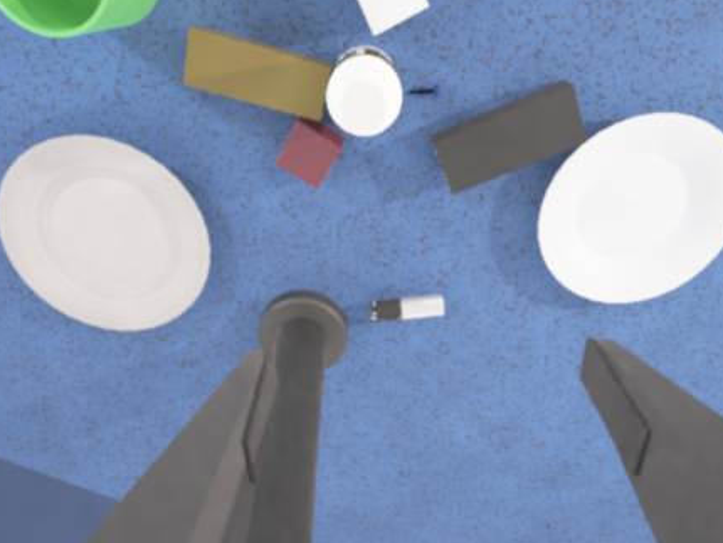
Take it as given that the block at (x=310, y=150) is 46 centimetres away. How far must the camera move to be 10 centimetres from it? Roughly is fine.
Going by the figure you gave, it's 36 centimetres.
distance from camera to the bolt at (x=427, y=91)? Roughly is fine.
The camera sees the bolt at (x=427, y=91) at a depth of 47 centimetres.
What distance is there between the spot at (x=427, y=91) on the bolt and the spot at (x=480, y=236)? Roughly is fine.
The vector from the spot at (x=427, y=91) on the bolt to the spot at (x=480, y=236) has a length of 14 centimetres.
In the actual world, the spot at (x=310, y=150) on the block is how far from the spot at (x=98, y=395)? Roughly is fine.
Going straight from the spot at (x=310, y=150) on the block to the spot at (x=98, y=395) covers 38 centimetres.
